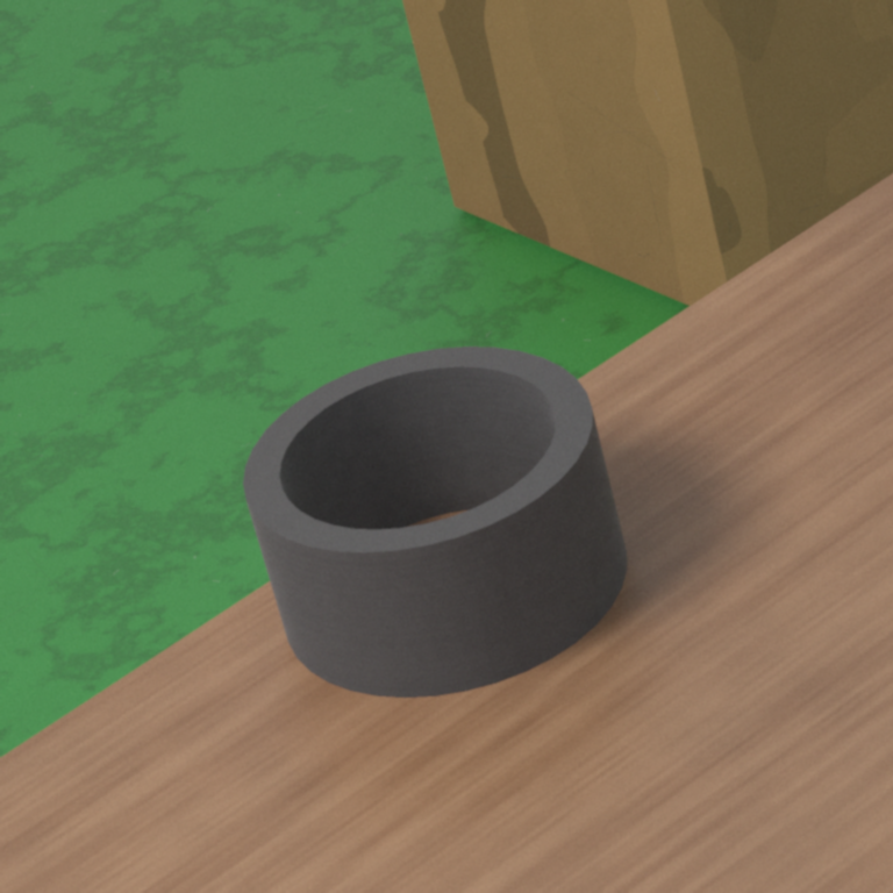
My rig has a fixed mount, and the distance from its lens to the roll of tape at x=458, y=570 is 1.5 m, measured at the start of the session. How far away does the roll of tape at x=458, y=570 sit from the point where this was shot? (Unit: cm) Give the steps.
Distance = 150.0 cm, as given
There's nothing to calculate: the depth is 150.0 cm.
